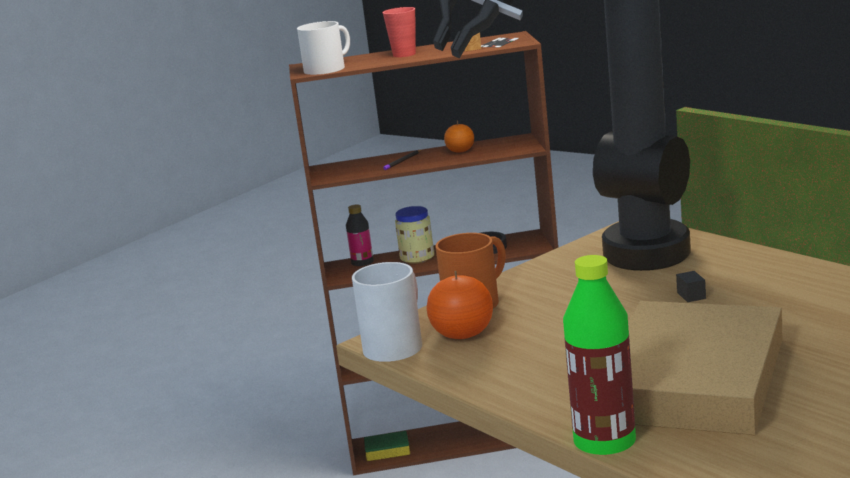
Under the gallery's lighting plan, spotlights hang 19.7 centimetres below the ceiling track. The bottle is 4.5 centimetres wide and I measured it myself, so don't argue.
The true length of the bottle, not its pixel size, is 14.7 centimetres.
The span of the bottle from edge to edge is 4.5 centimetres.
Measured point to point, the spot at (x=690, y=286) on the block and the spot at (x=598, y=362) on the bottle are 28.2 centimetres apart.
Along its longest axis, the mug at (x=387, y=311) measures 8.9 centimetres.
